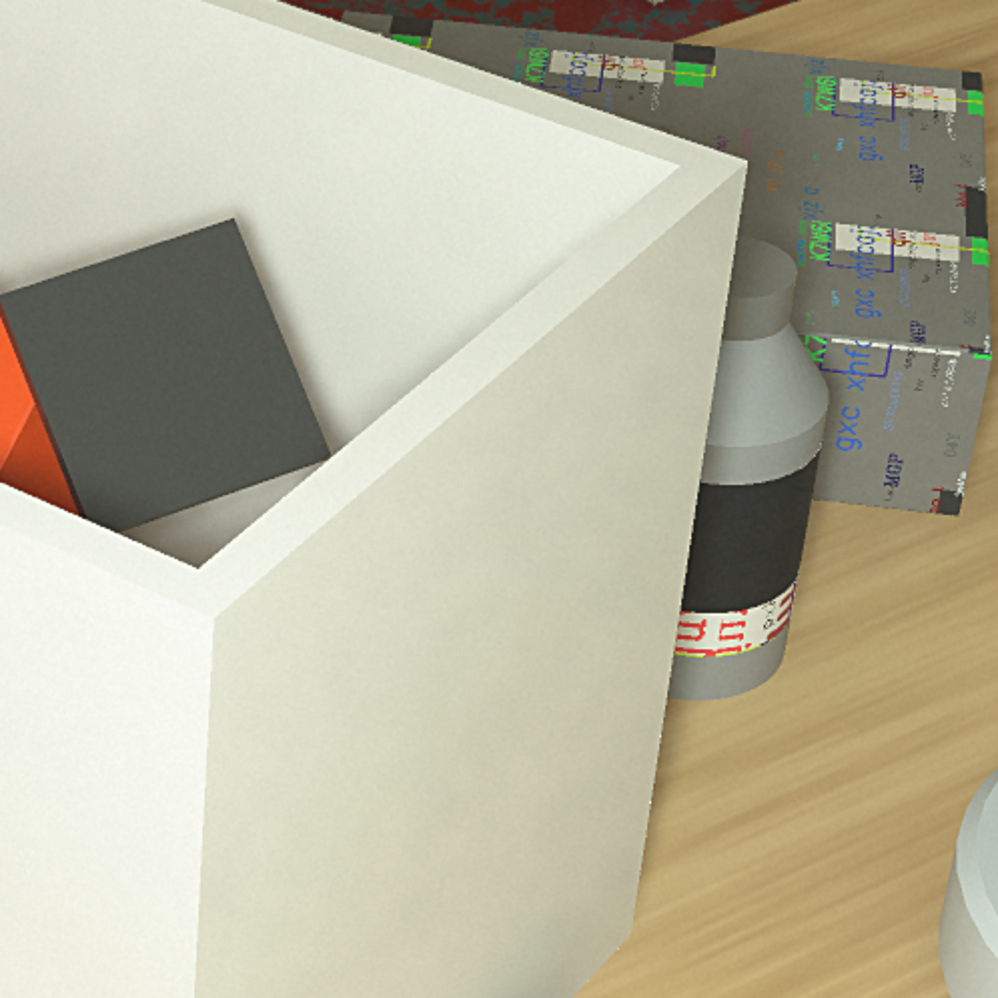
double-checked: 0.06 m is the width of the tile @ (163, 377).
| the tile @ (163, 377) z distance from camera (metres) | 0.81 |
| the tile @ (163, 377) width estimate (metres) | 0.06 |
